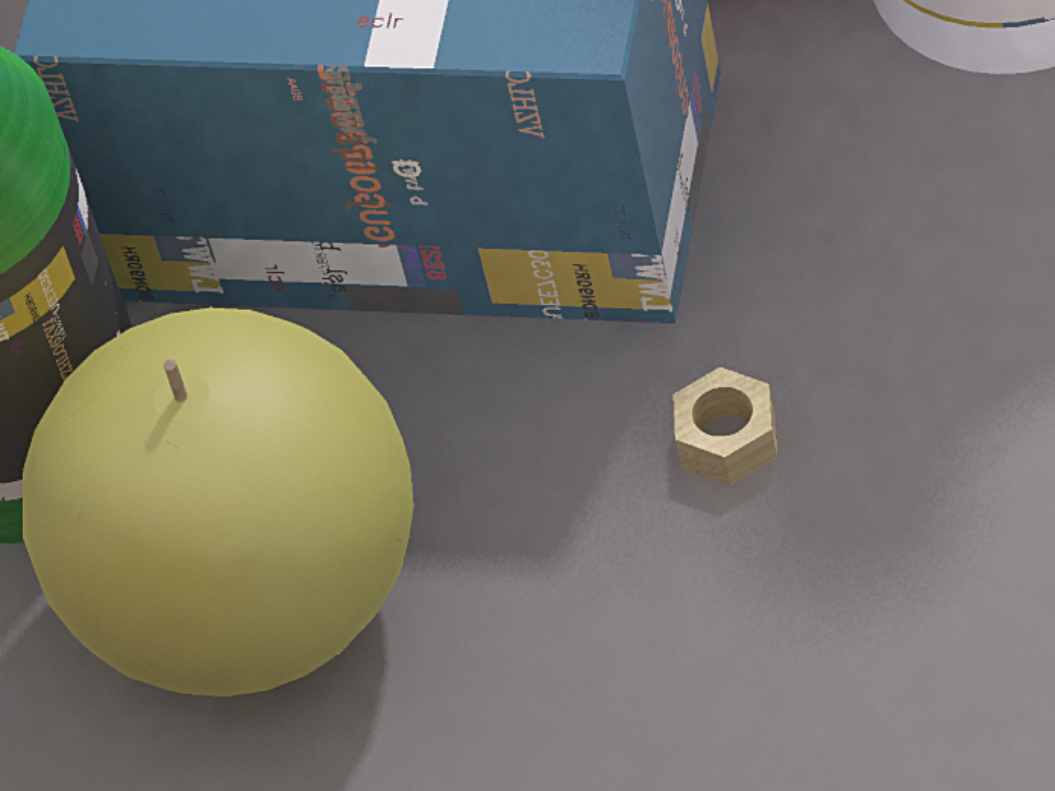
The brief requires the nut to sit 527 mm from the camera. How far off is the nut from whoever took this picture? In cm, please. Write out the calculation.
Real span ≈ 2.0 cm
Edges: (676, 429), (774, 423)
Apparent span = sqrt((774 - 676)^2 + (429 - 423)^2) = 98 px
Focal length ≈ 5020 px
Depth = focal length * real span / apparent span = 5020 * 2.0 / 98 = 102.4 cm
